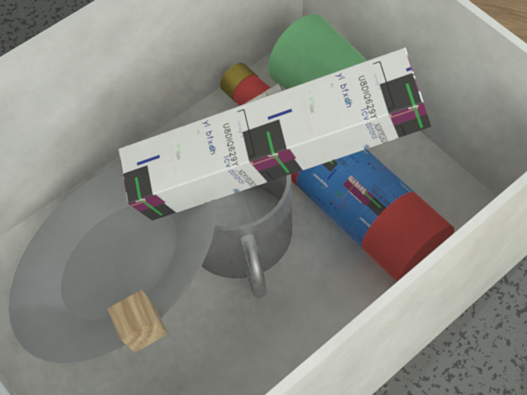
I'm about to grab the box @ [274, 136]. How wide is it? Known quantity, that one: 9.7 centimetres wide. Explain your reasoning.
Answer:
Physical span: about 9.7 cm (as stated)
Answer: 9.7 cm
